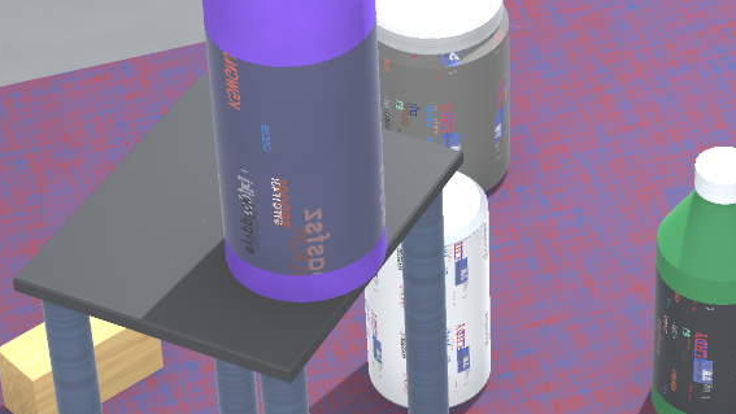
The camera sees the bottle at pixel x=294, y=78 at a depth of 116.3 centimeters.
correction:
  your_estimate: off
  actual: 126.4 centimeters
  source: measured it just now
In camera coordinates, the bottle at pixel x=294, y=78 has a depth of 126.4 centimeters.
